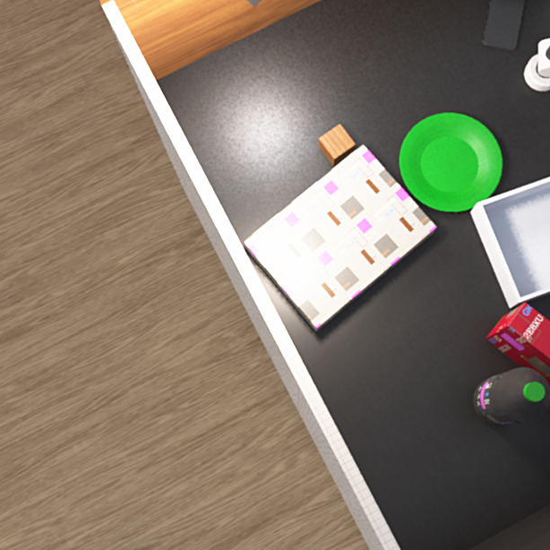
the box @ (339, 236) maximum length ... 0.3 m.
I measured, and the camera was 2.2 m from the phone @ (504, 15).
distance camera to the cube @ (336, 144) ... 2.1 m.
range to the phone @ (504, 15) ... 2.2 m.
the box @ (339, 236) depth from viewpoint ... 2 m.
